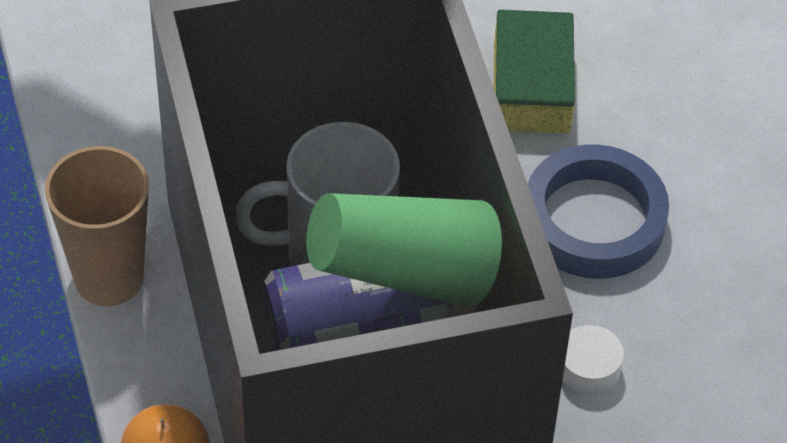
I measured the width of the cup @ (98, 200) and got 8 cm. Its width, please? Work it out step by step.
Physical span = 8.0 cm (as stated)
Answer: 8.0 cm
